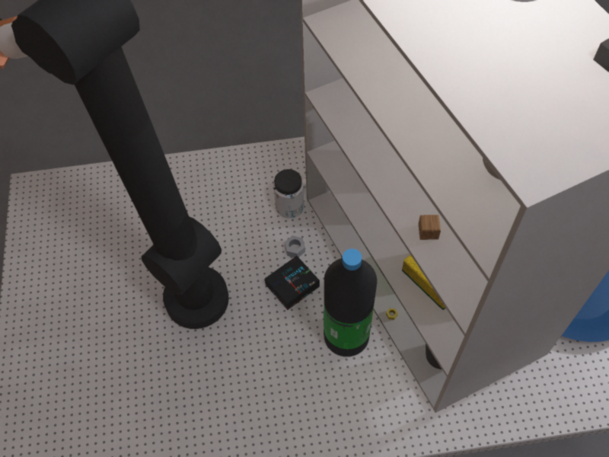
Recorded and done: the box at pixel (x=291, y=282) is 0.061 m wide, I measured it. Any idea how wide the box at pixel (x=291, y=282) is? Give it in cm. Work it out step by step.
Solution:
True size = 6.1 cm (as stated)
No estimate is needed, so the answer is 6.1 cm.
